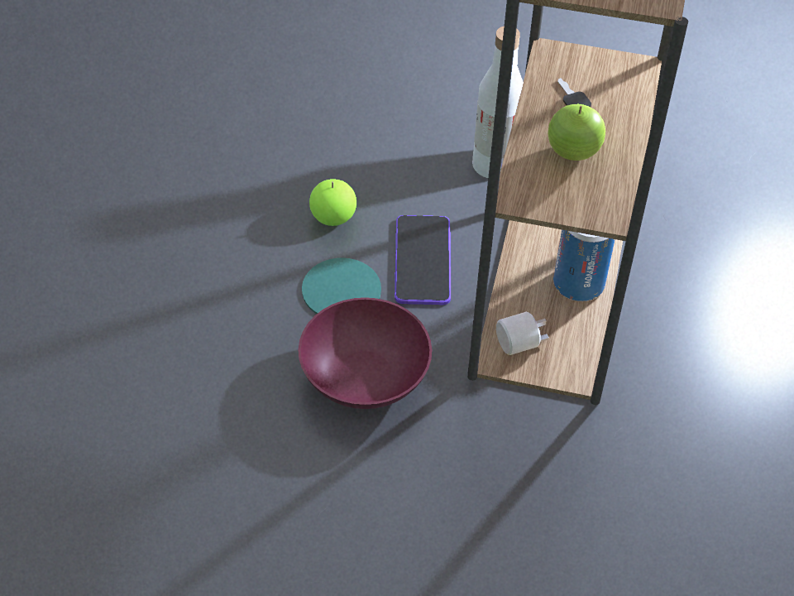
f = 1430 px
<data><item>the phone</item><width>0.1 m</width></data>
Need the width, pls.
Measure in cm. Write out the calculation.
Actual span ≈ 10.0 cm (from the question)
So the width is 10.0 cm.
